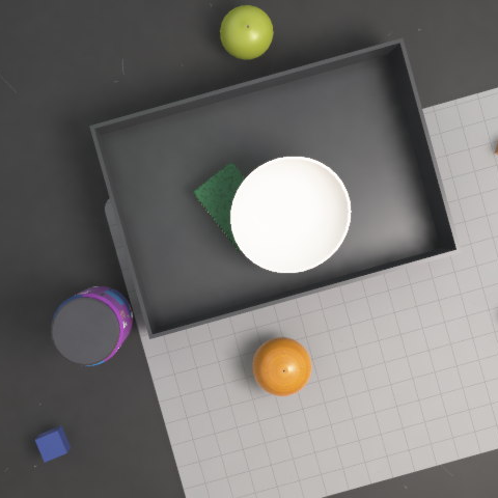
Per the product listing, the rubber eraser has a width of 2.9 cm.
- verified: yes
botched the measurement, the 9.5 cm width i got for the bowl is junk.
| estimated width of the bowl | 14 cm |
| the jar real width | 7.8 cm |
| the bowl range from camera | 110.5 cm |
